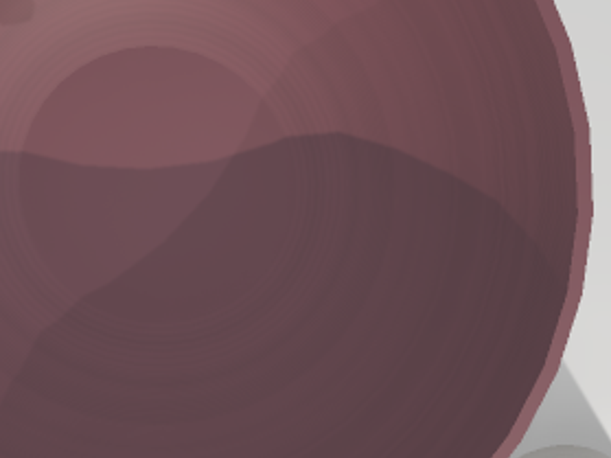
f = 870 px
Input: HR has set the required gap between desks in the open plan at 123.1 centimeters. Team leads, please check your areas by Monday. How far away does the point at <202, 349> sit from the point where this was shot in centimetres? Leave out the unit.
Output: 24
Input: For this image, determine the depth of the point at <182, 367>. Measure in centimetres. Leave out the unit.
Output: 24
